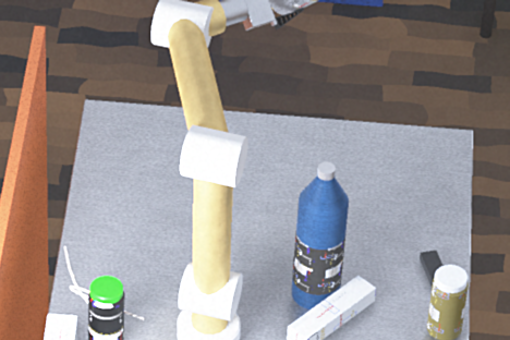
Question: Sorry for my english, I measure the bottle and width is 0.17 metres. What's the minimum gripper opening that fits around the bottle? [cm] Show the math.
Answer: Actual span ≈ 17.0 cm (as stated)
Answer: 17.0 cm
